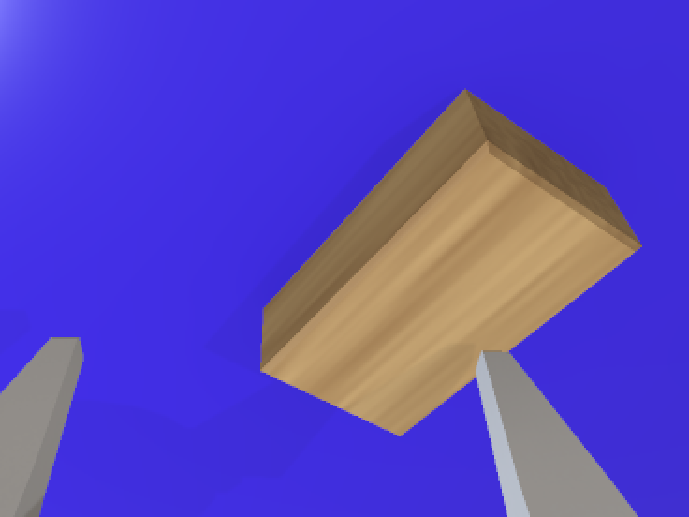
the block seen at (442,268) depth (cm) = 13.5
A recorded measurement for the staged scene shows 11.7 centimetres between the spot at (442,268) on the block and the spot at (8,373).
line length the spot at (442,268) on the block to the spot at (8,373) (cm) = 11.7
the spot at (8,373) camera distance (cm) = 17.9
